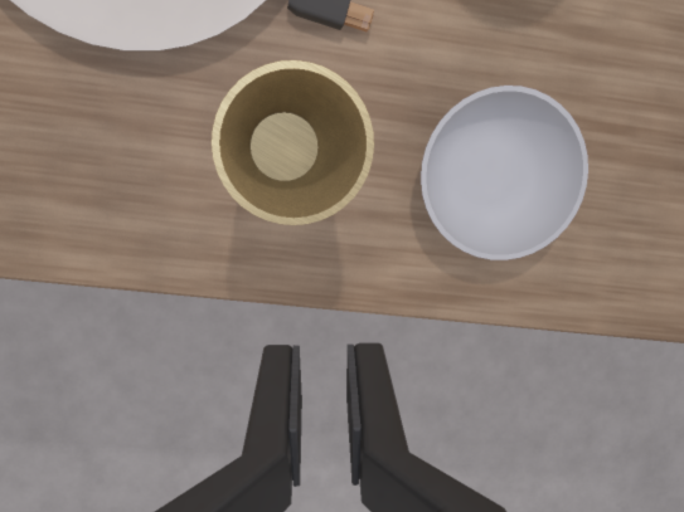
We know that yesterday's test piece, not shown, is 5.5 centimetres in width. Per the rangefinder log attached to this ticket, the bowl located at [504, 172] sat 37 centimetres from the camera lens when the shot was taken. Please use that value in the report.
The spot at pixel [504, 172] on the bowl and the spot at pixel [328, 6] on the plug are 15.4 centimetres apart.
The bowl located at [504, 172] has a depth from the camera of 37 centimetres.
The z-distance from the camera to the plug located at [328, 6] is 32.5 centimetres.
